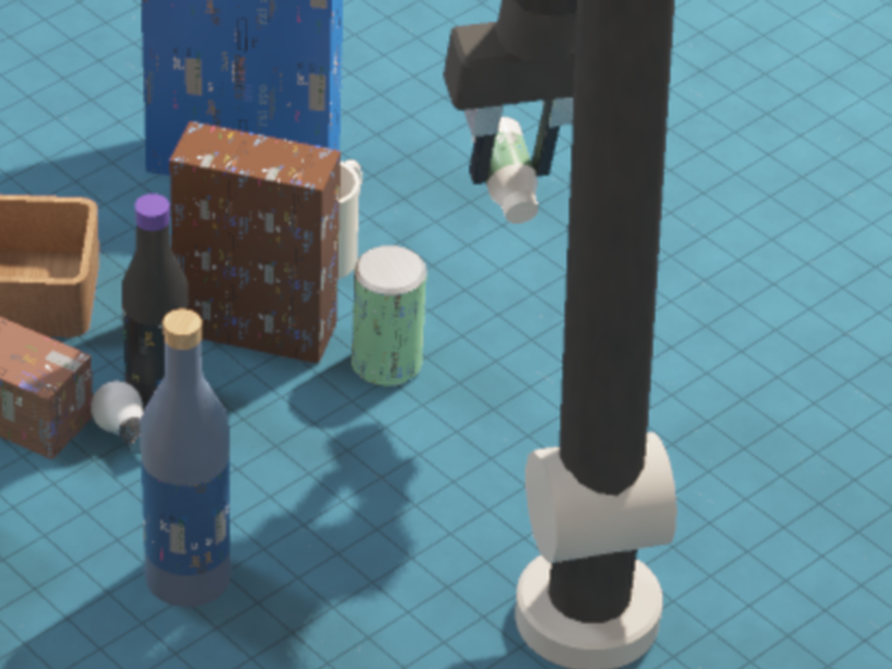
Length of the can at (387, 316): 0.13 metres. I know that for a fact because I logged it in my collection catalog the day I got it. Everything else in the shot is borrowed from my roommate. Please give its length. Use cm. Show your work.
Physical size ≈ 13.0 cm (given)
So the length is 13.0 cm.
